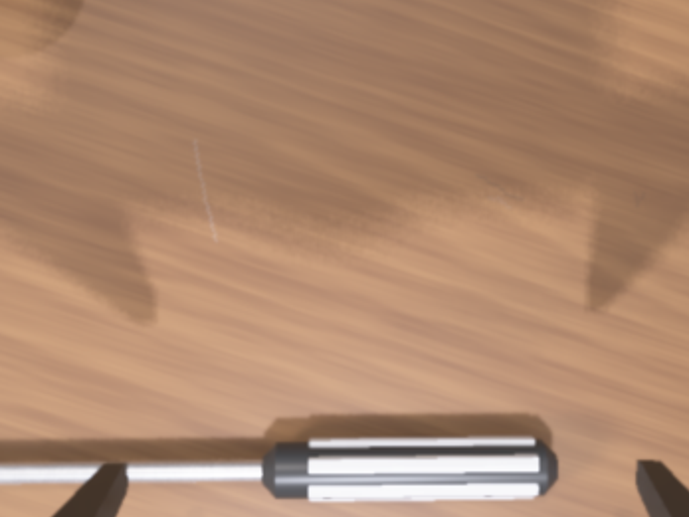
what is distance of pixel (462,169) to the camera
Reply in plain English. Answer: The camera is separated from pixel (462,169) by 21.5 centimeters.
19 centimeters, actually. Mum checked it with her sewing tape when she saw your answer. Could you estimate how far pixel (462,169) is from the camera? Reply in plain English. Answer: The camera sees pixel (462,169) at a depth of 19 centimeters.
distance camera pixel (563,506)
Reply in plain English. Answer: The range from the camera to pixel (563,506) is 19.1 centimeters.
